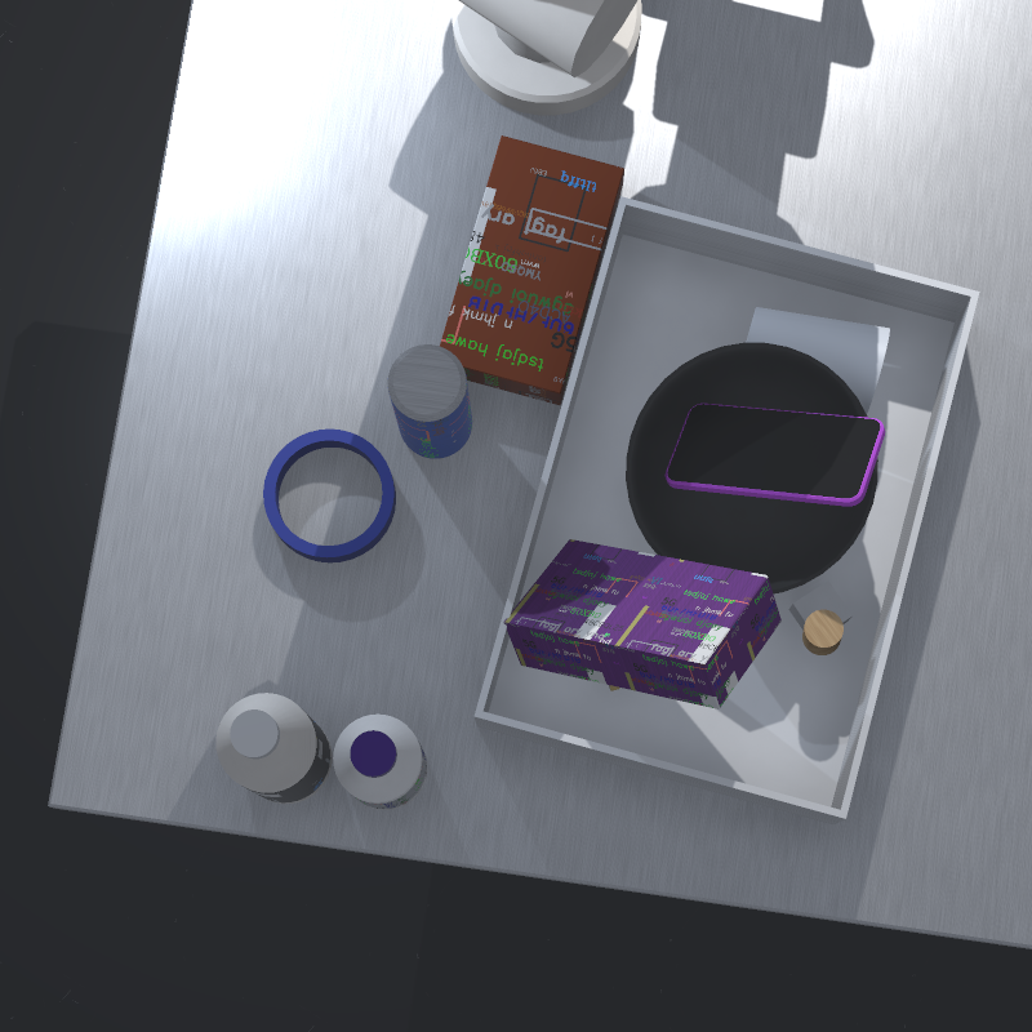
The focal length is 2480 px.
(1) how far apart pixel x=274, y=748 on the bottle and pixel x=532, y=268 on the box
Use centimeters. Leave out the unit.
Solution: 42
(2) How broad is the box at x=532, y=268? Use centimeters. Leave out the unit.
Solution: 9
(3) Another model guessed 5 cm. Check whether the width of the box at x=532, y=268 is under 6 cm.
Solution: no
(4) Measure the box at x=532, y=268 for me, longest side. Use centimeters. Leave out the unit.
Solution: 18
